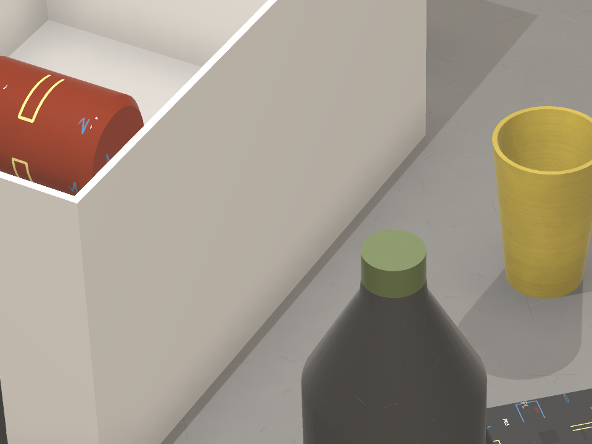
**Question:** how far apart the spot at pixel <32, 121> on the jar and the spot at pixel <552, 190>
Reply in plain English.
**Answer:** Roughly 1.1 feet.

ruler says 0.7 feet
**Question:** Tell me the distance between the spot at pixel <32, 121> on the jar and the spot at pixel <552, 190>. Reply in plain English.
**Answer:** According to the information above, 0.7 feet.

